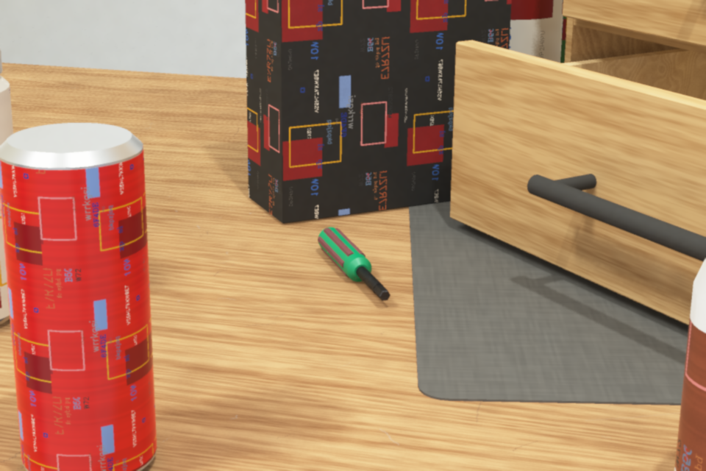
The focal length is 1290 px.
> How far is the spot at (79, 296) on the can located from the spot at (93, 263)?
They're about 1.3 cm apart.
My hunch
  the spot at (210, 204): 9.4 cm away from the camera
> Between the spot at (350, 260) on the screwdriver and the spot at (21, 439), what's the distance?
roughly 25.1 cm
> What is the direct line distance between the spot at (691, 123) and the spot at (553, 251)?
Estimated: 13.1 cm.
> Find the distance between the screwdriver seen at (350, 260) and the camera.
70.7 cm, roughly.
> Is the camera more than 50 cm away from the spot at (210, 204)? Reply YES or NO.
YES
